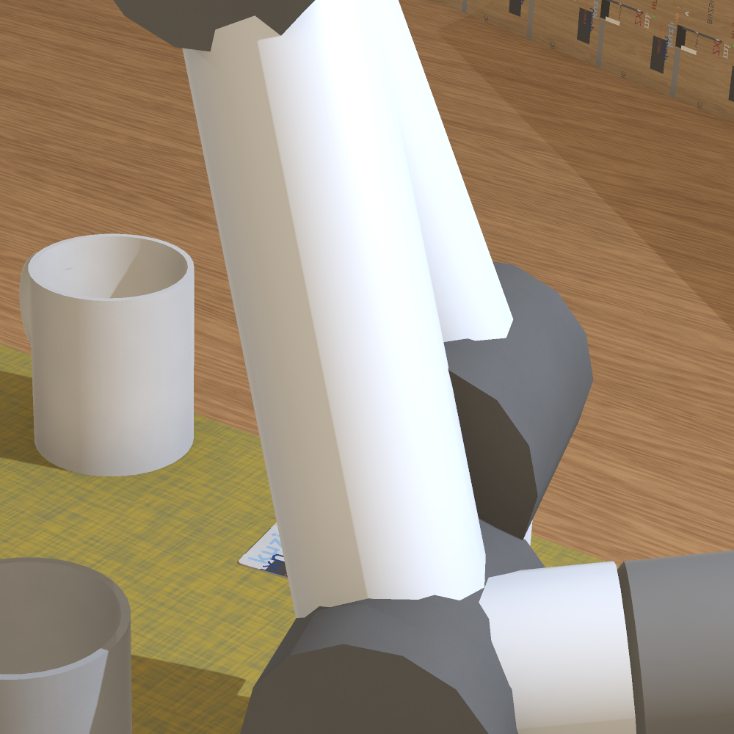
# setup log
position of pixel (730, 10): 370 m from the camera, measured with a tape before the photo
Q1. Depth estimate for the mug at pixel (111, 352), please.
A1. ~97.2 centimetres.

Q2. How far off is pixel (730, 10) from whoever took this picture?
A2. That 370 m doesn't fit this picture. I'd estimate 365.2 centimetres.

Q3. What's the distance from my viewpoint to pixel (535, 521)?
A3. ~245.1 centimetres.

